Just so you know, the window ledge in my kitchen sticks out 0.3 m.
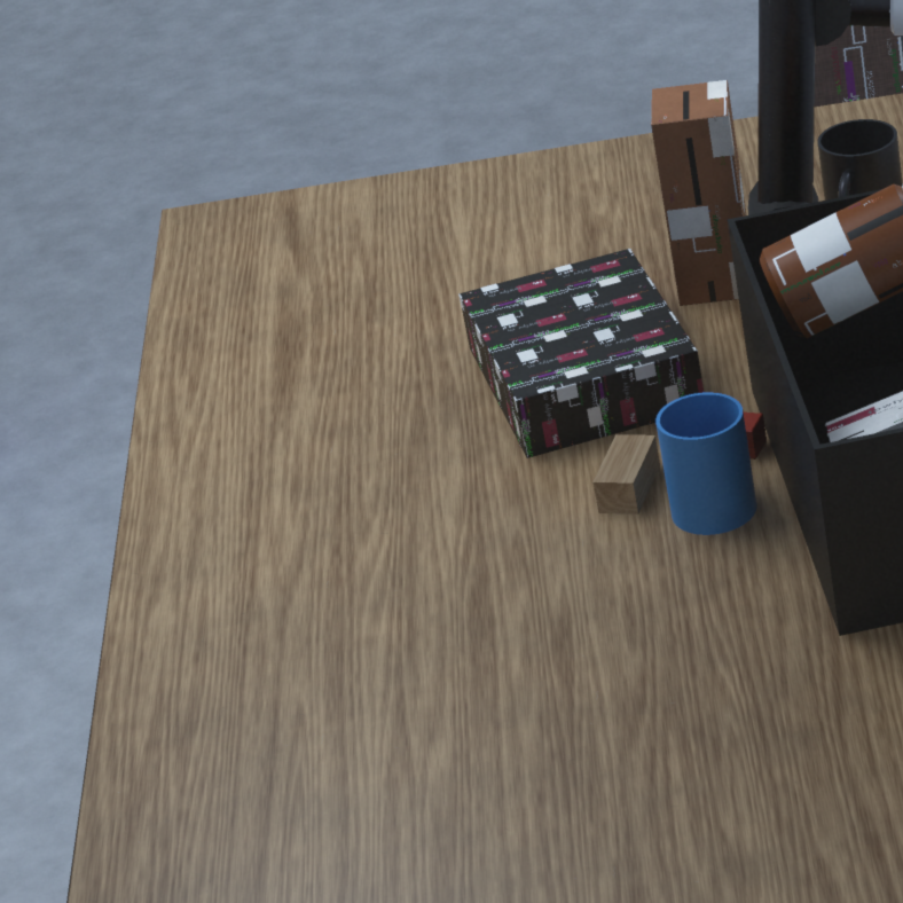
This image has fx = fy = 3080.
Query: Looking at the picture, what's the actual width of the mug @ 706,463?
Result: It measures about 0.07 m.
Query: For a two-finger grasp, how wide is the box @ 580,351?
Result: Probably around 0.17 m.
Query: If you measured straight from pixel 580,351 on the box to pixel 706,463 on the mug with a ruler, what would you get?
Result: They're about 0.24 m apart.
